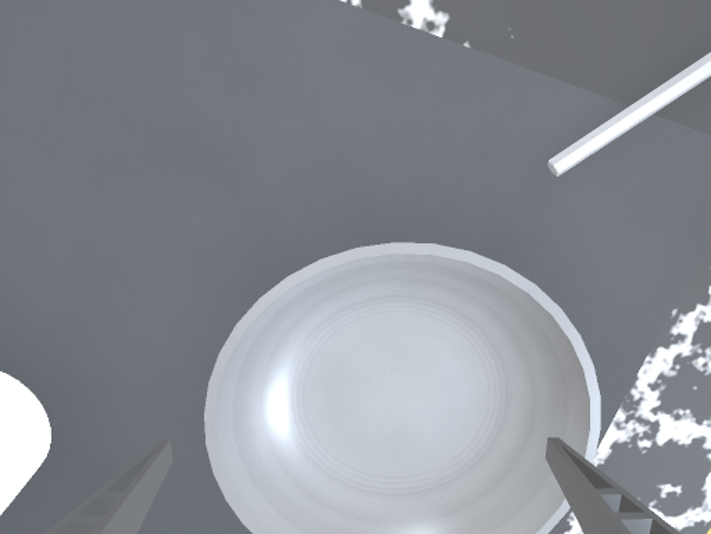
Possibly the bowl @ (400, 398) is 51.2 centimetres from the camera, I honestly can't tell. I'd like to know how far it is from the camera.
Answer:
15.8 centimetres
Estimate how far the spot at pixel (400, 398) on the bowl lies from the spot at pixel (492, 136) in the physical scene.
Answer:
8.9 centimetres
